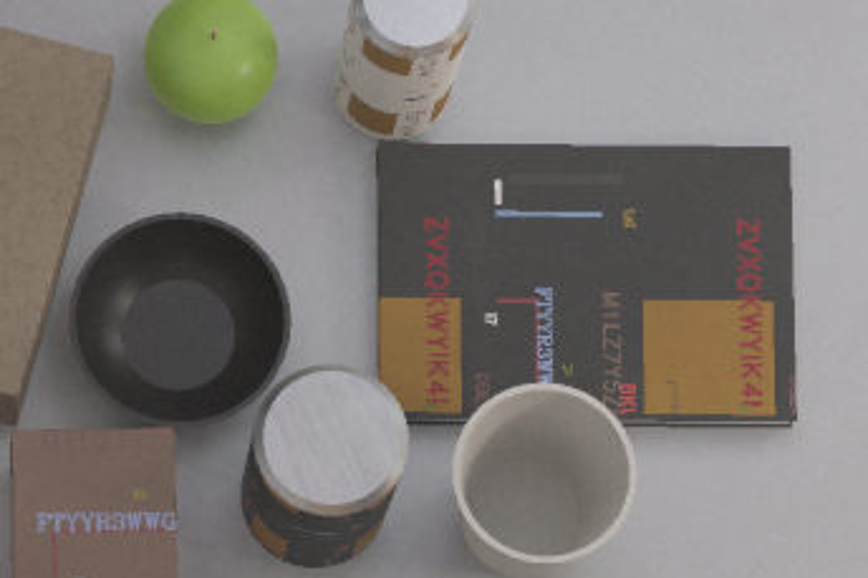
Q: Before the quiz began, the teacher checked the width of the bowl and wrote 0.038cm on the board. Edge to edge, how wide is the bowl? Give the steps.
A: 0.038cm can't be right, so I'll go by the picture.
Distance ≈ 217.5 cm
Opposite edges: (102, 242), (256, 396)
Size in the image = √((256 − 102)² + (396 − 242)²) = 218 px
Focal length ≈ 4880 px
Actual size = distance × size in the image / focal length = 217.5 × 218 / 4880 = 9.7 cm
